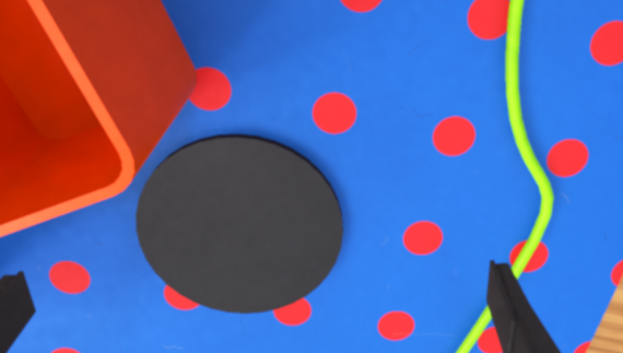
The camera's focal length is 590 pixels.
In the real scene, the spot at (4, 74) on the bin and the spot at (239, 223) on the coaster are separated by 107 mm, point to point.
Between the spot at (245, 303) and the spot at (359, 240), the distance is 61 mm.
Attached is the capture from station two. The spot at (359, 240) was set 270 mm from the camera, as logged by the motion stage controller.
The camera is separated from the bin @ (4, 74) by 238 mm.
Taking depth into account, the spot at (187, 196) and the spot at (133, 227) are 32 mm apart.
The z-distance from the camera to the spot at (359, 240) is 270 mm.
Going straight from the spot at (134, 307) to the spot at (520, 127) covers 195 mm.
